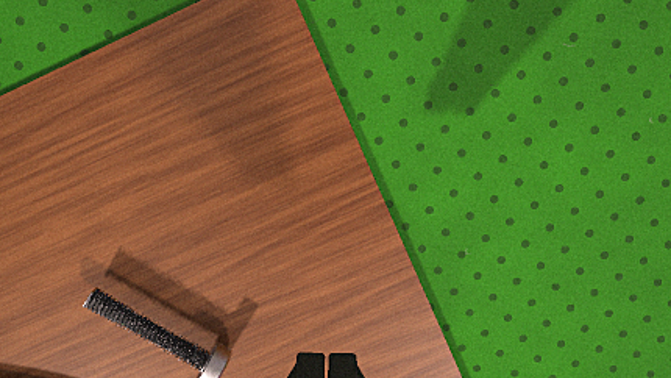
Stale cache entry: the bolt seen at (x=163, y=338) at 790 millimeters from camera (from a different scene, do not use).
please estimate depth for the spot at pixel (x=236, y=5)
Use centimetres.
about 17.3 centimetres
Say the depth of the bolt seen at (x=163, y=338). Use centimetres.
about 19 centimetres
